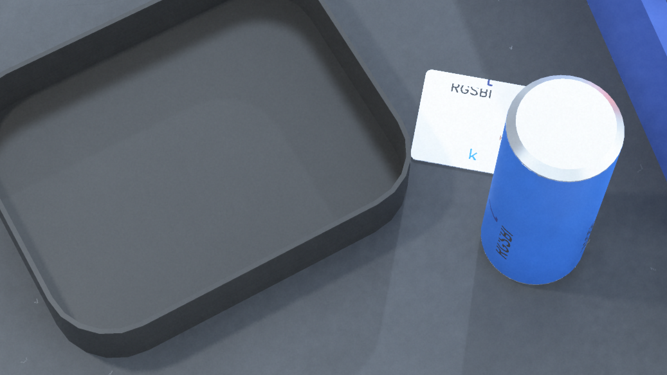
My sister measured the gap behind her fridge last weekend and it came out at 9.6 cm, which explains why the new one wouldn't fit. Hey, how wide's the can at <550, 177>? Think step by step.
Distance from the camera: about 83.4 cm
Edge pixels: (494, 167), (605, 192)
Size in pixels = sqrt((605 - 494)^2 + (192 - 167)^2) = 114 px
Focal length: about 1810 px
True size = distance from the camera * size in pixels / focal length = 83.4 * 114 / 1810 = 5.3 cm
